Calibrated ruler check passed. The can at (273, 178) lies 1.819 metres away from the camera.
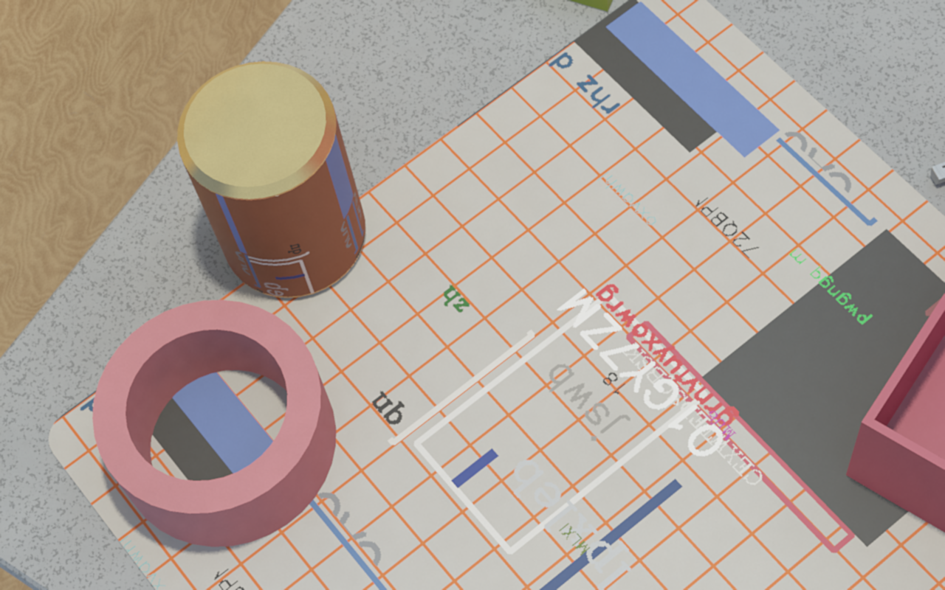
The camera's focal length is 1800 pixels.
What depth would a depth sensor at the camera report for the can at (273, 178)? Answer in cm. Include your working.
Depth ≈ 181.9 cm (as stated)
So the depth is 181.9 cm.
